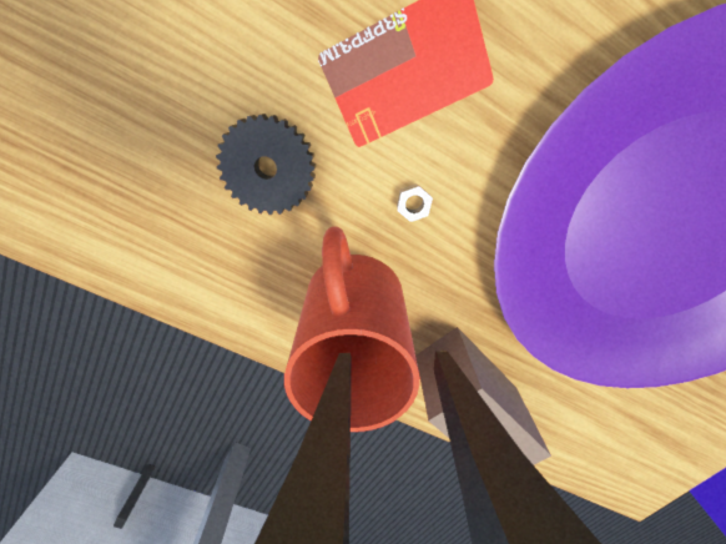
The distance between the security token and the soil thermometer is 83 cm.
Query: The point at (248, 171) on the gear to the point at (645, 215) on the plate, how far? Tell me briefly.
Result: It's about 25.4 cm.
